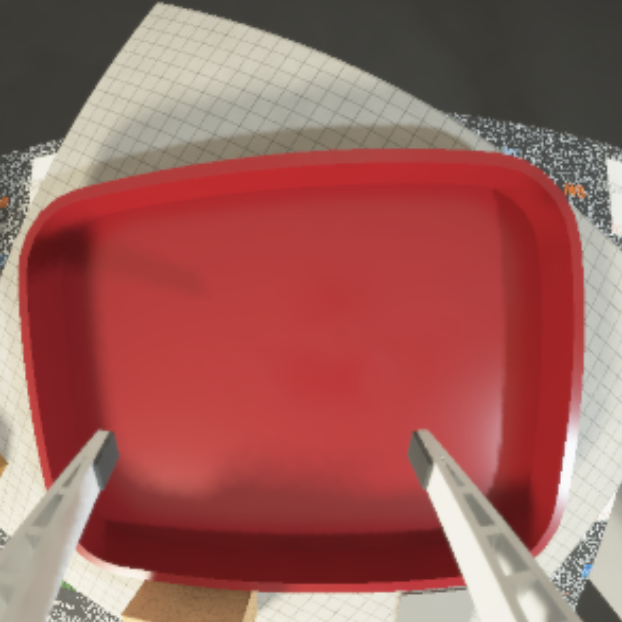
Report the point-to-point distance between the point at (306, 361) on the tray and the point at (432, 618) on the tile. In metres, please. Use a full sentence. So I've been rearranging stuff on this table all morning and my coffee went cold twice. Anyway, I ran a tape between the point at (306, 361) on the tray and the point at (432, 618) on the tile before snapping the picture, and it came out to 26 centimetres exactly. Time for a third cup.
The distance from the point at (306, 361) on the tray to the point at (432, 618) on the tile is 0.26 metres.
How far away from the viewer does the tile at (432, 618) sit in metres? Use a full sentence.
The tile at (432, 618) has a depth from the camera of 0.285 metres.
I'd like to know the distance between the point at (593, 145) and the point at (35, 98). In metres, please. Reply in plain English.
Straight-line distance, the point at (593, 145) to the point at (35, 98): 1.801 metres.
